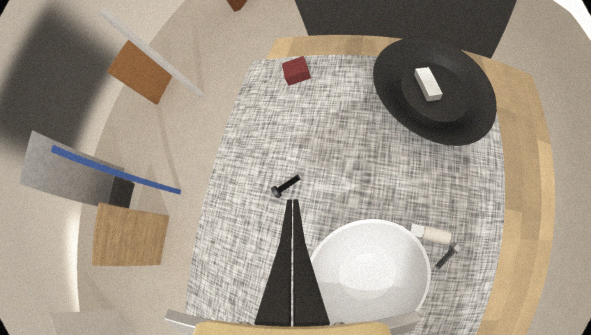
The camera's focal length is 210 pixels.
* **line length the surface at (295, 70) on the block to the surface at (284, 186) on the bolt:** 166 mm
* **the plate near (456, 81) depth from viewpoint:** 208 mm
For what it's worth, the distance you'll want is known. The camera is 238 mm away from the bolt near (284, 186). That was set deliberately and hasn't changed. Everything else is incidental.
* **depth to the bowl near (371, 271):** 186 mm
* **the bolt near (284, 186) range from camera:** 238 mm
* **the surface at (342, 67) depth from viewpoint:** 273 mm
